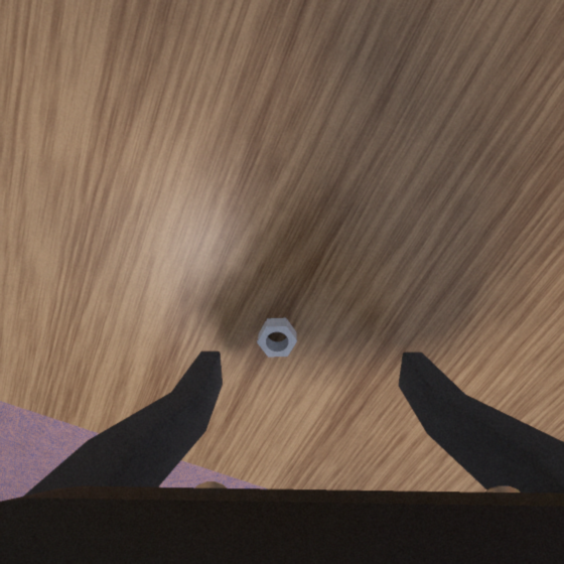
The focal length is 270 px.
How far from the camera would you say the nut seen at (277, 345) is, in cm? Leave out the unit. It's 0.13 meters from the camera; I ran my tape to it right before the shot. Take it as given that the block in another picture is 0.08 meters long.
13

